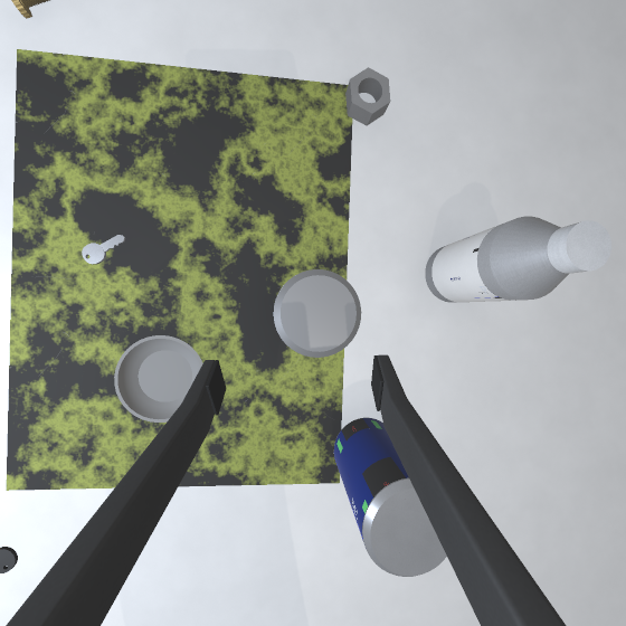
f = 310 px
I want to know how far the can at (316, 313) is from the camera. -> 17.9 cm
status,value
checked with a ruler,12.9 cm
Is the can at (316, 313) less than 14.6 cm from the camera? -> yes
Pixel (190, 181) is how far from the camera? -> 21.6 cm
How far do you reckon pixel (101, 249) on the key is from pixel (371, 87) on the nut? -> 22.3 cm
